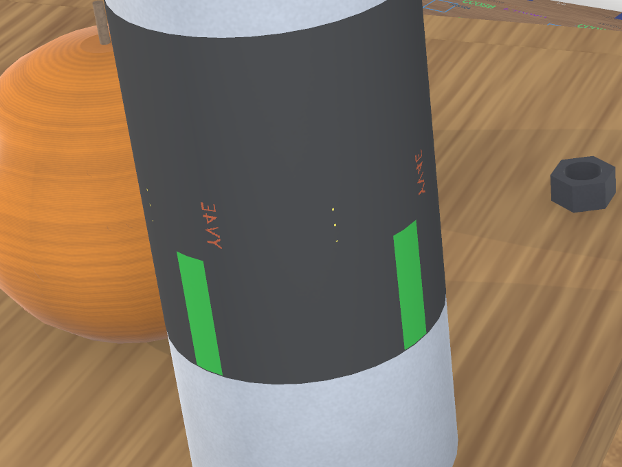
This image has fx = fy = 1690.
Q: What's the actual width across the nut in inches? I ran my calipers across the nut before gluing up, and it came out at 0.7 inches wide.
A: 0.7 inches
